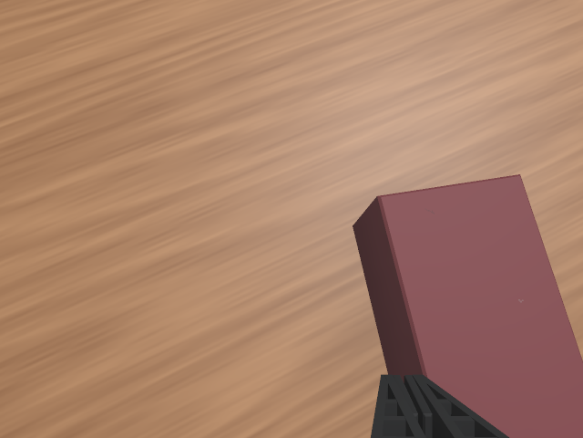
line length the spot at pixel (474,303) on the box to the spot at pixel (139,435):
107 millimetres
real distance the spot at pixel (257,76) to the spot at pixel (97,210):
77 millimetres
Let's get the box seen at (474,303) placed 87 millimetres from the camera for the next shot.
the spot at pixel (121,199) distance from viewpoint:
188 millimetres
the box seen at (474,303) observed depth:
158 millimetres
